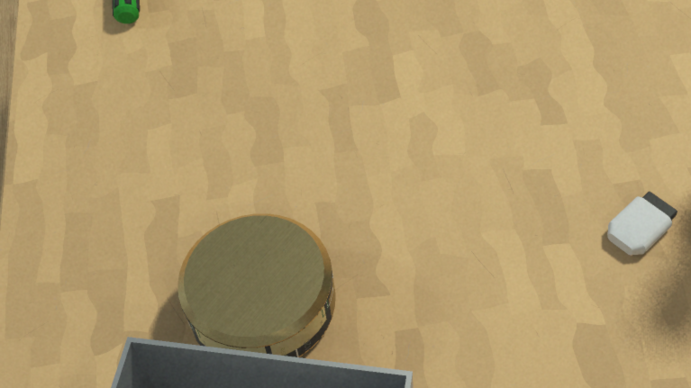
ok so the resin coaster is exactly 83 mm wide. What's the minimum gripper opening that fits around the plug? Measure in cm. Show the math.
Depth ≈ 58.8 cm
Endpoints: (625, 207), (657, 239)
Span in pixels = sqrt((657 - 625)^2 + (239 - 207)^2) = 45 px
Focal length ≈ 1000 px
Actual span = depth * span in pixels / focal length = 58.8 * 45 / 1000 = 2.6 cm
